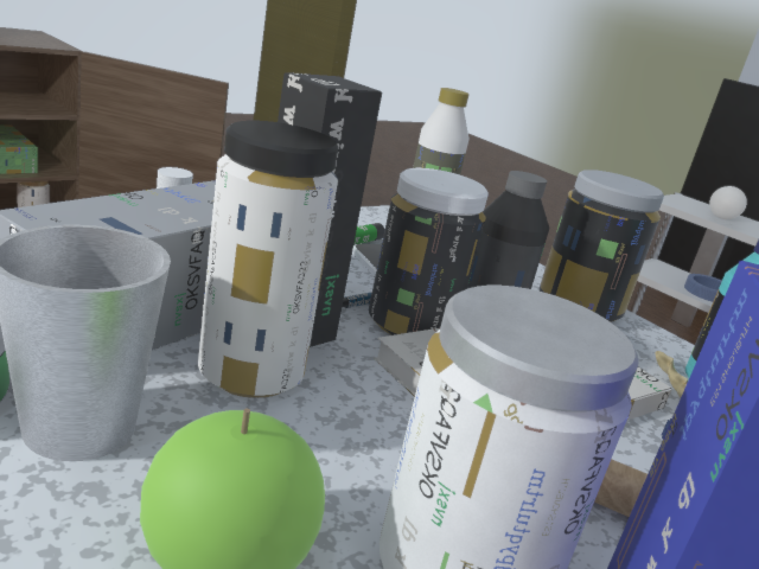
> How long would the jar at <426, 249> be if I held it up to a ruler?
11.6 cm
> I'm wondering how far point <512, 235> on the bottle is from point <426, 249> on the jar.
9.4 cm
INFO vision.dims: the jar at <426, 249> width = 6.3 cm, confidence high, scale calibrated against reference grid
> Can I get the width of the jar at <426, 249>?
6.3 cm
